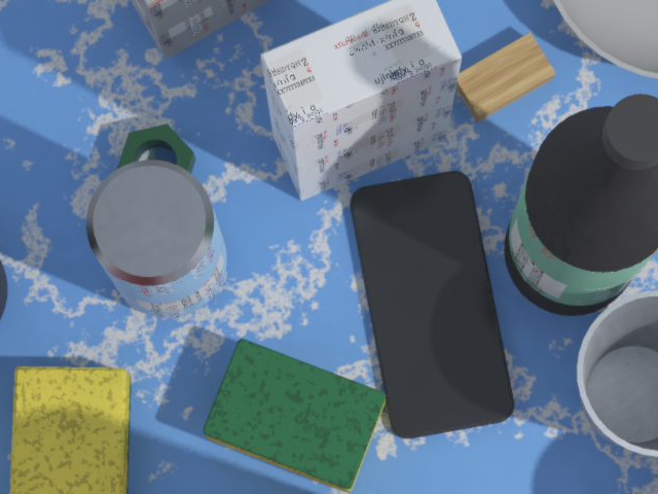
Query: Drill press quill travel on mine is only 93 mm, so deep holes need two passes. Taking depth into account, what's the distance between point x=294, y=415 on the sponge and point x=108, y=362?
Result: 116 mm.
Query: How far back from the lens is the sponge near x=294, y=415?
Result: 1170 mm.
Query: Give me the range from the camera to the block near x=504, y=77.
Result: 1221 mm.
